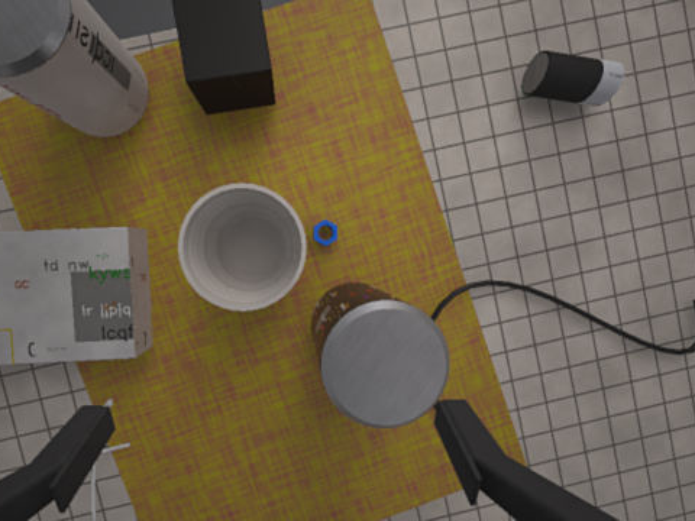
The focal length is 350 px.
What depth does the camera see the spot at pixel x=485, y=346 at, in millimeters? The camera is separated from the spot at pixel x=485, y=346 by 328 millimetres.
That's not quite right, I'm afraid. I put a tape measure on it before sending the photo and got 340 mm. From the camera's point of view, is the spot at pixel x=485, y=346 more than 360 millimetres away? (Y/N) N
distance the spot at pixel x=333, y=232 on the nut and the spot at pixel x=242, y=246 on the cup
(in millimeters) Measured point to point, the spot at pixel x=333, y=232 on the nut and the spot at pixel x=242, y=246 on the cup are 80 millimetres apart.
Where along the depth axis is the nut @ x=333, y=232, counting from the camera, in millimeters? The nut @ x=333, y=232 sits 302 millimetres from the camera.
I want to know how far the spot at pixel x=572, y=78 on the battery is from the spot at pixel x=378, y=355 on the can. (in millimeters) The vector from the spot at pixel x=572, y=78 on the battery to the spot at pixel x=378, y=355 on the can has a length of 280 millimetres.
